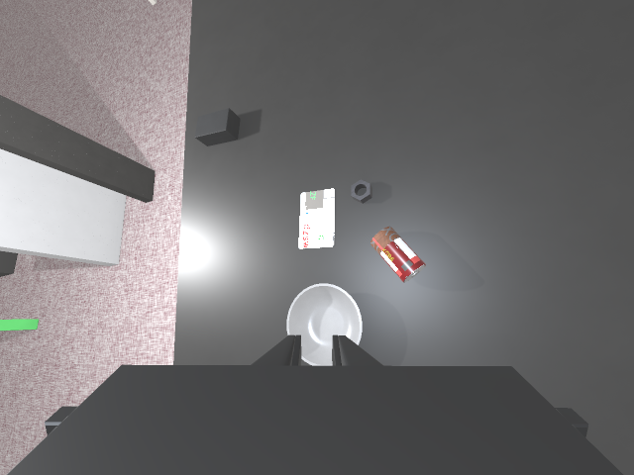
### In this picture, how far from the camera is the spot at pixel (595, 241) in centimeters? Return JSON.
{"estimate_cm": 29}

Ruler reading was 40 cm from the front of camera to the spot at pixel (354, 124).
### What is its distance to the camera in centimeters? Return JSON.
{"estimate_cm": 40}

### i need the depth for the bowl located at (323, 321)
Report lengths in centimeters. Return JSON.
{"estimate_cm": 34.8}

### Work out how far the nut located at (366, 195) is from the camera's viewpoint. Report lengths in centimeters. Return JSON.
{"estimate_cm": 35.5}

